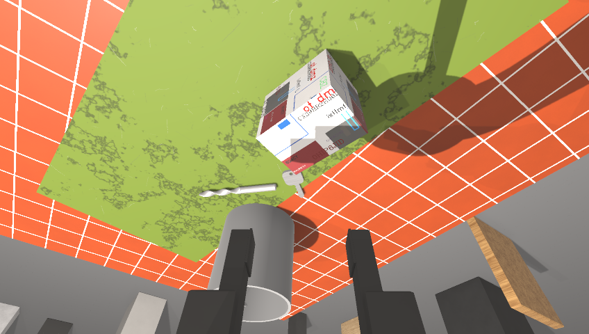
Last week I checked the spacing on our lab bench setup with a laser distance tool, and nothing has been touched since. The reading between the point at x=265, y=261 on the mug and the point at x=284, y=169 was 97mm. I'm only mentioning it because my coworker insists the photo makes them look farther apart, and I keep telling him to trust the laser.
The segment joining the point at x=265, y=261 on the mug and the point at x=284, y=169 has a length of 97mm.
